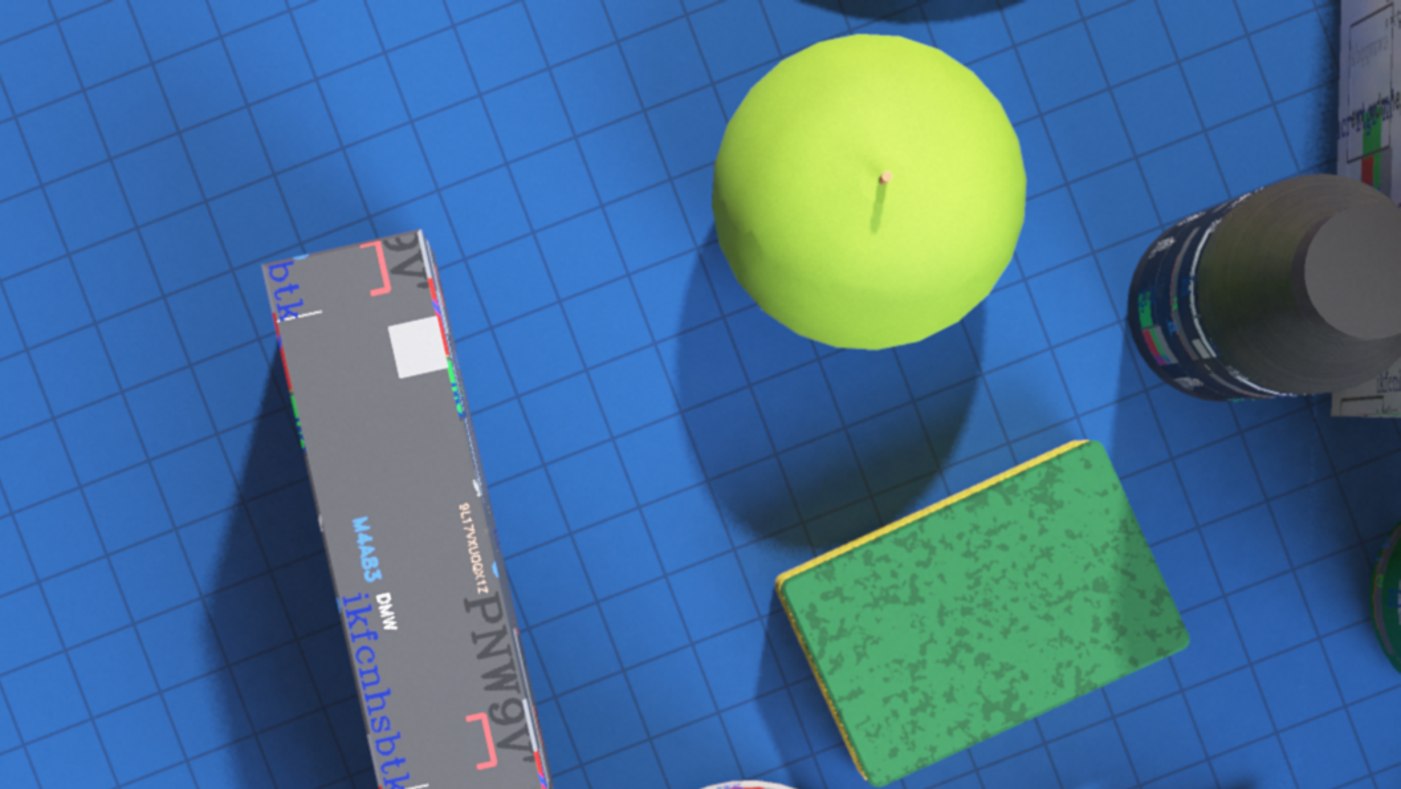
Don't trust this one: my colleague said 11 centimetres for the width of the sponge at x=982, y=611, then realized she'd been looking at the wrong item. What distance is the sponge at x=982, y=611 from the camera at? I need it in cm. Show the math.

Physical span ≈ 6.1 cm
Edge pixels: (934, 505), (1030, 718)
Span in the image = √((1030 - 934)² + (718 - 505)²) = 234 px
Focal length ≈ 3100 px
Depth = focal length · physical span / span in the image = 3100 · 6.1 / 234 = 80.8 cm
